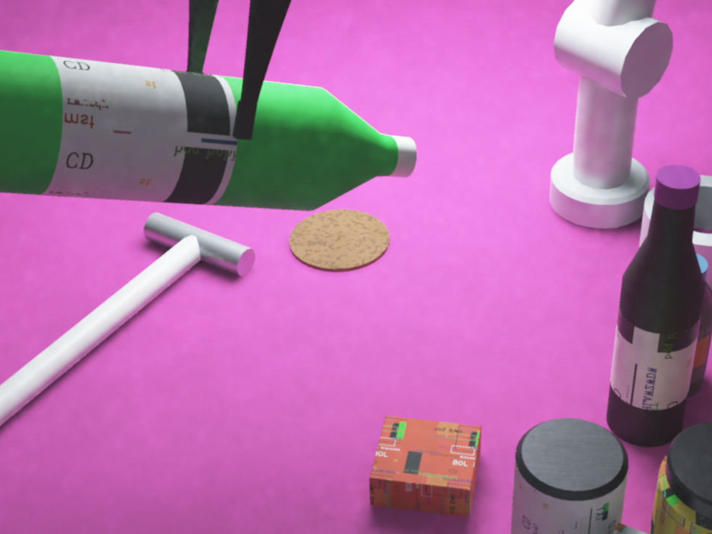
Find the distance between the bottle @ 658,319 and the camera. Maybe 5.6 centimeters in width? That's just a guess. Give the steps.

True span ≈ 5.8 cm
Endpoints: (620, 299), (700, 312)
Apparent span = √((700 − 620)² + (312 − 299)²) = 81 px
Focal length ≈ 1300 px
Depth = focal length × true span / apparent span = 1300 × 5.8 / 81 = 93.1 cm
